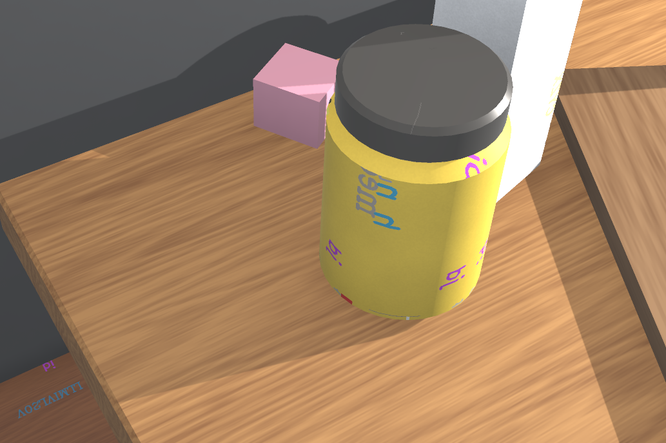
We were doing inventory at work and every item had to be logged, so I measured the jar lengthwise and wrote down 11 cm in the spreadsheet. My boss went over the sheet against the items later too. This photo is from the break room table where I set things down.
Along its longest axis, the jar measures 11 cm.
